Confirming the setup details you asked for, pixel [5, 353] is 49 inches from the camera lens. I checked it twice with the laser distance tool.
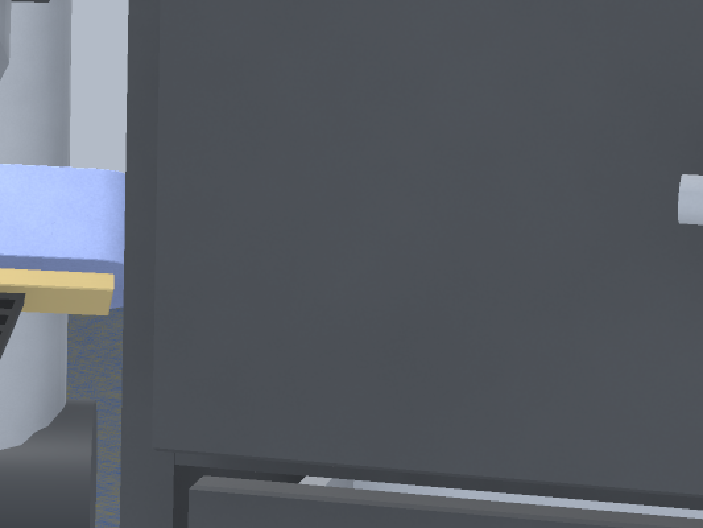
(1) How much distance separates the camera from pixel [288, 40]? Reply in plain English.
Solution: It's 26 inches away.
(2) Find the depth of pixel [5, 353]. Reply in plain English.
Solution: It's 49 inches, as stated.
